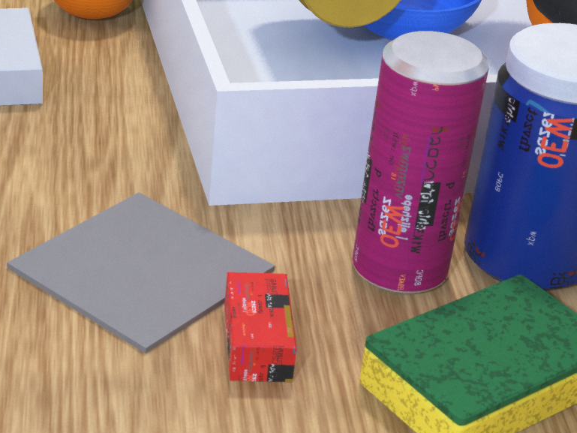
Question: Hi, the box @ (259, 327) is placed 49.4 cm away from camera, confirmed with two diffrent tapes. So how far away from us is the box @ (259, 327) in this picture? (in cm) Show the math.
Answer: Distance from the camera: about 49.4 cm (your figure)
Answer: 49.4 cm
